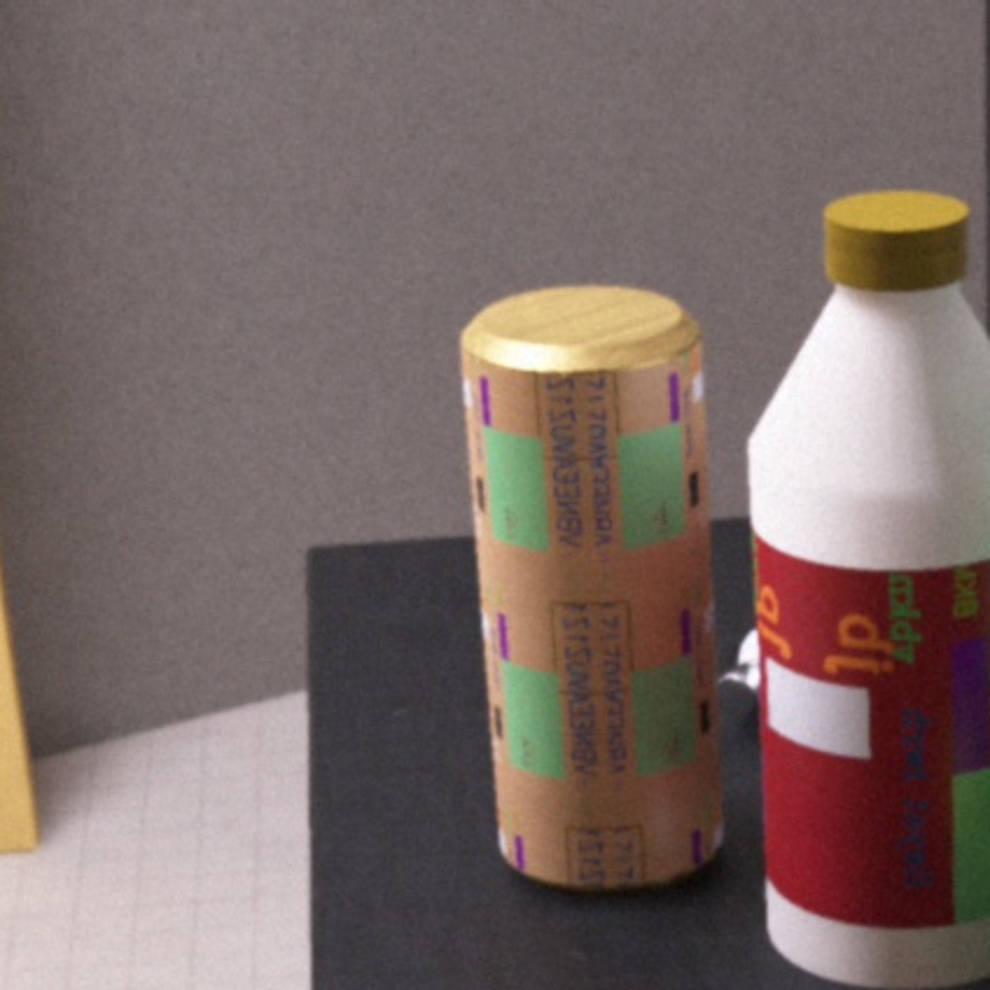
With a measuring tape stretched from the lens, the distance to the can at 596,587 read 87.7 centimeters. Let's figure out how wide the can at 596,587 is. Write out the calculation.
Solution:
Distance = 87.7 cm (as stated)
Opposite edges: (483, 596), (711, 586)
Size in the image = sqrt((711 - 483)**2 + (596 - 586)**2) = 228 px
Focal length ~ 3400 px
Real size = distance * size in the image / focal length = 87.7 * 228 / 3400 = 5.9 cm
